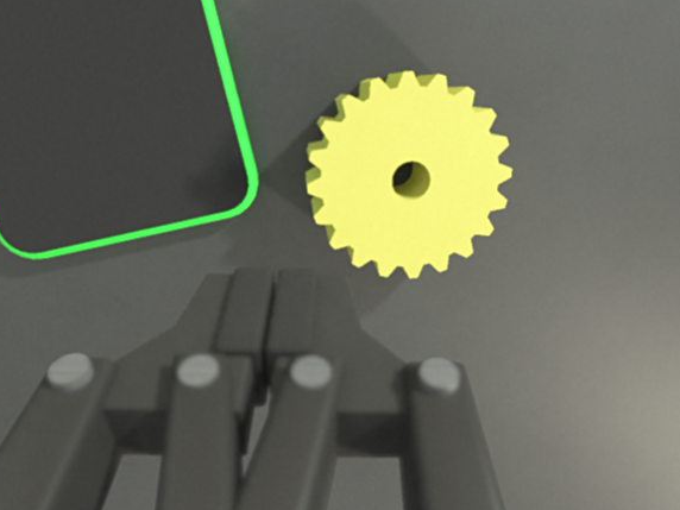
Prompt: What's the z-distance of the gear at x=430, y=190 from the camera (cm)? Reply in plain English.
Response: That's 14.3 centimeters.

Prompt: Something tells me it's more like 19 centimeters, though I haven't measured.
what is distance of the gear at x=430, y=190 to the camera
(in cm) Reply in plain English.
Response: Maybe 14.3 centimeters.

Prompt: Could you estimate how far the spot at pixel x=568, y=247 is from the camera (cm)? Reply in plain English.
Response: The depth is 17.6 centimeters.

